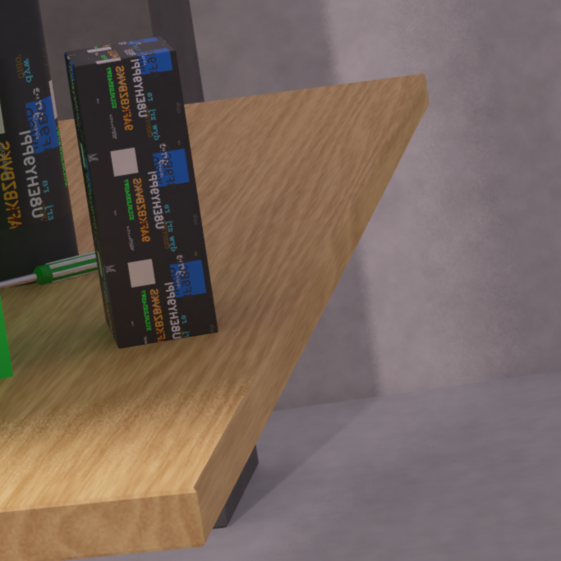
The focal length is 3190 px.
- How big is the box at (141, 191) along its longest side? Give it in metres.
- 0.18 m
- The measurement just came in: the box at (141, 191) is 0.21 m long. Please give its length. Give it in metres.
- 0.21 m
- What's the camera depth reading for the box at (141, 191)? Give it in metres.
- 2.16 m
